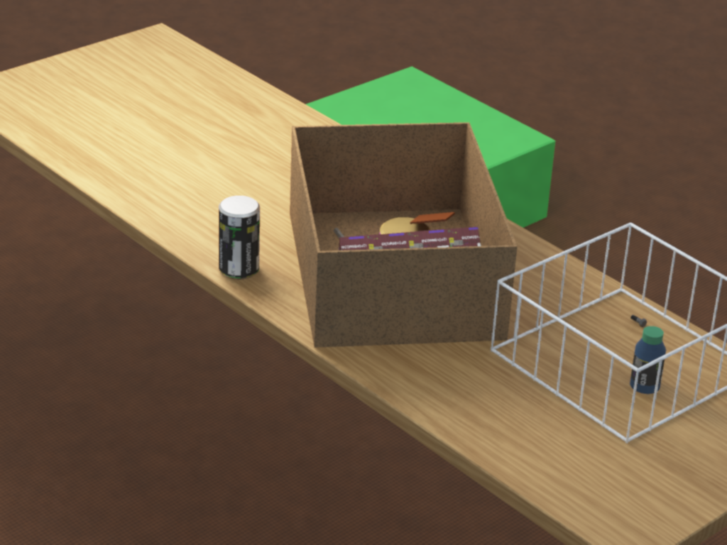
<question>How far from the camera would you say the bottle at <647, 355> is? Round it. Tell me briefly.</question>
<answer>It's roughly 2.6 metres from the lens.</answer>
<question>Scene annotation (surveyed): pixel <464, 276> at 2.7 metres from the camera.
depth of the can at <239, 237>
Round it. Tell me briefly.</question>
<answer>The depth is 2.8 metres.</answer>
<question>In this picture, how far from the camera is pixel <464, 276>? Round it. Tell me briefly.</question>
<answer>That's 2.7 metres.</answer>
